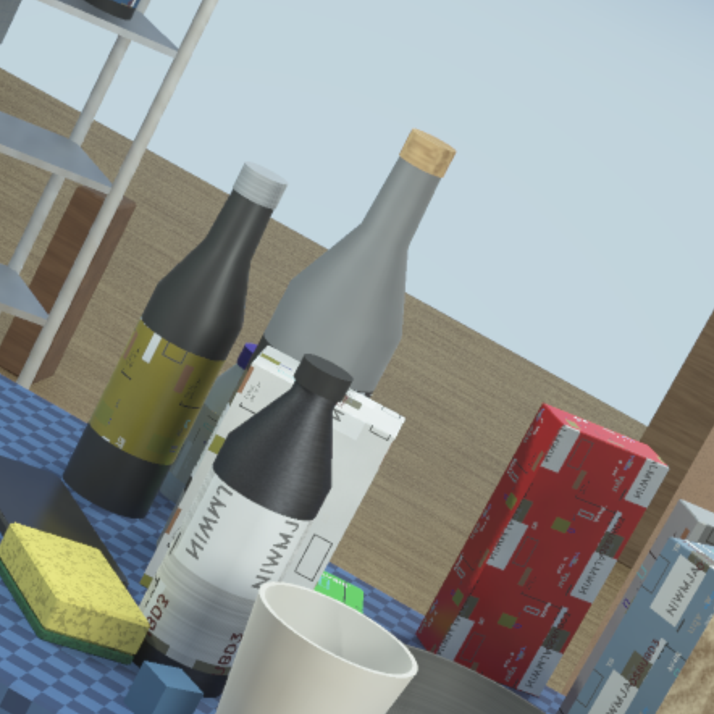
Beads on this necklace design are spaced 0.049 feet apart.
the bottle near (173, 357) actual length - 0.8 feet
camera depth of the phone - 5.8 feet
